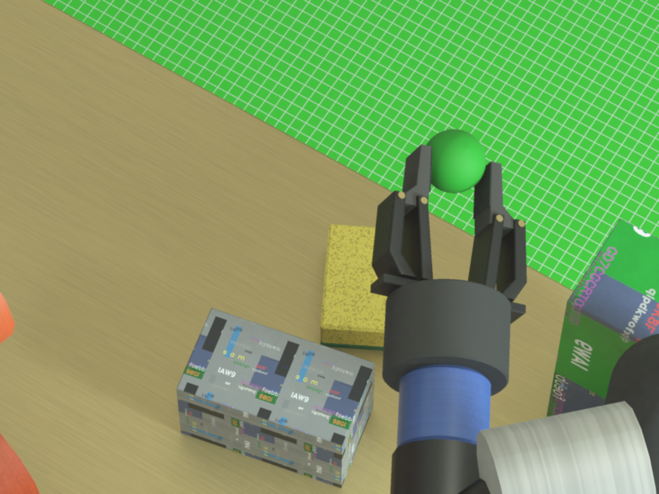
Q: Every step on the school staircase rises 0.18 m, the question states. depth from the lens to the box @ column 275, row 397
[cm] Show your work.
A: Real span ~ 14.0 cm
Edges: (186, 366), (365, 428)
Span in the image = sqrt((365 - 186)**2 + (428 - 366)**2) = 189 px
Focal length ~ 2860 px
Distance from the camera = focal length * real span / span in the image = 2860 * 14.0 / 189 = 211.9 cm
